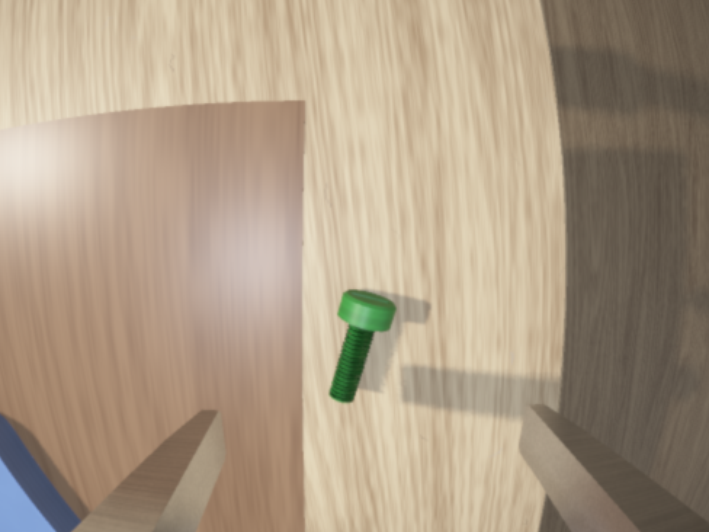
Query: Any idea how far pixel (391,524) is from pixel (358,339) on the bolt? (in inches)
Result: 4in.
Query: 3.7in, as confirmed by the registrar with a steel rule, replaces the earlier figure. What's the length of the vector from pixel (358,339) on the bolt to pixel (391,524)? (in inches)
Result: 3.7in.
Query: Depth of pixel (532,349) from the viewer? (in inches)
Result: 6in.
